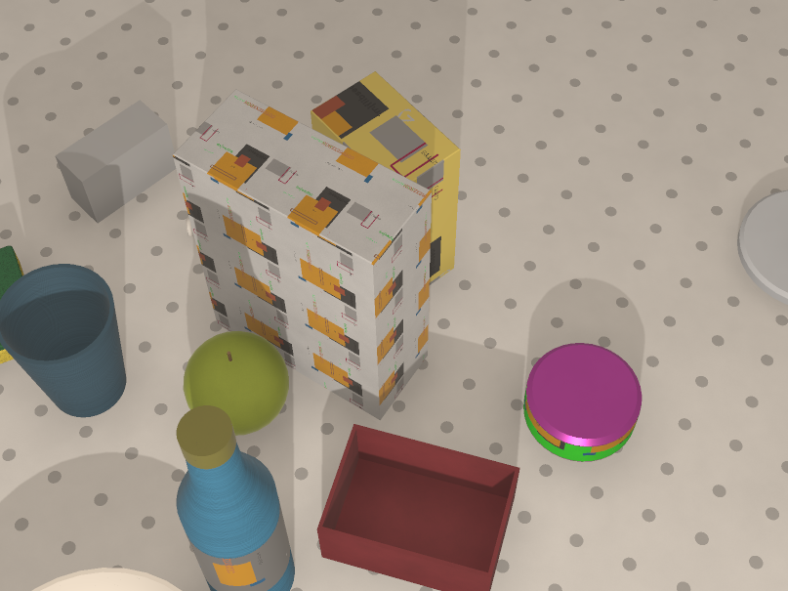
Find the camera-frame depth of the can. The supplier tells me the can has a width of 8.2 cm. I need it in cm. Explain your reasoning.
Real size = 8.2 cm (as stated)
Edge pixels: (526, 386), (636, 417)
Apparent size = sqrt((636 - 526)**2 + (417 - 386)**2) = 114 px
Focal length ~ 1210 px
Distance from the camera = focal length * real size / apparent size = 1210 * 8.2 / 114 = 87.0 cm
